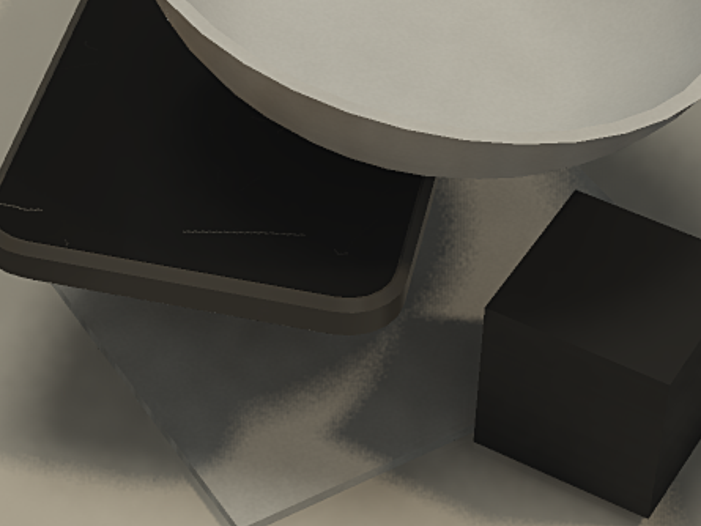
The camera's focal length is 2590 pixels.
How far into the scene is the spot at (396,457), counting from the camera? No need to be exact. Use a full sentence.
Along the camera's viewing axis, the spot at (396,457) is 0.45 m out.

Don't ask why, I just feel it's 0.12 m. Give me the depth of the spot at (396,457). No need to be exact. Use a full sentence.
The depth of the spot at (396,457) is 0.45 m.

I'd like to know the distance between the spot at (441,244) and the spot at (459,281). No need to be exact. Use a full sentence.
The Euclidean distance from the spot at (441,244) to the spot at (459,281) measures 0.01 m.

